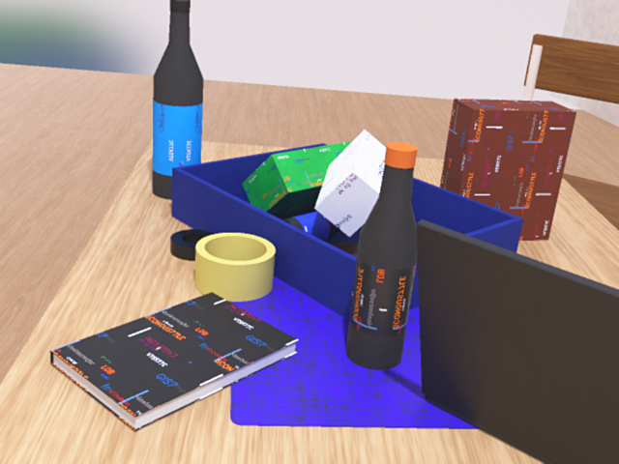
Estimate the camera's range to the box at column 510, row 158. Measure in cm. 110.4 centimeters or so.
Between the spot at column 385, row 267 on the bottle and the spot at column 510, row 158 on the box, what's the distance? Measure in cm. 44.2 centimeters
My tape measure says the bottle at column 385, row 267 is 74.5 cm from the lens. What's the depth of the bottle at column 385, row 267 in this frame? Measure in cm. 74.5 centimeters from the camera.
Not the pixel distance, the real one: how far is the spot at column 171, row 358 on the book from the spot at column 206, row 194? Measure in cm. 35.2 centimeters
